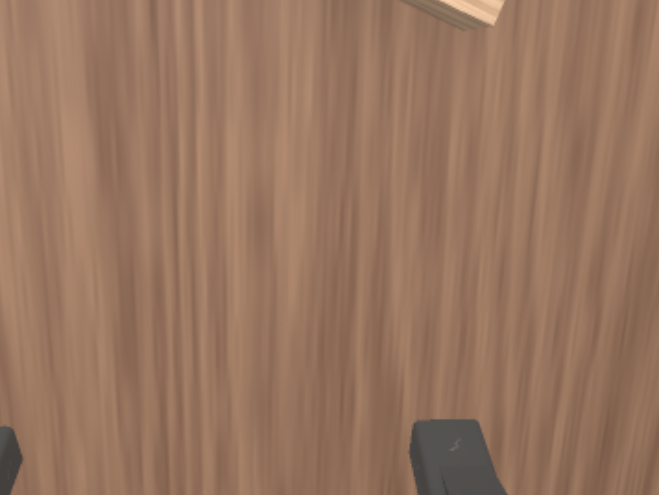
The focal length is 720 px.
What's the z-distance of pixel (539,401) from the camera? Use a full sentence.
Along the camera's viewing axis, pixel (539,401) is 28.1 cm out.

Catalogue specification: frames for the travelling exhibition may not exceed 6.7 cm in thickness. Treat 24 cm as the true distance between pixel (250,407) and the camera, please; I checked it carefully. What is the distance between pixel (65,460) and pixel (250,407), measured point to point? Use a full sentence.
The direct distance between pixel (65,460) and pixel (250,407) works out to 6.4 cm.

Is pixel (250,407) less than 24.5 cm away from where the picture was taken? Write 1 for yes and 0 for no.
1

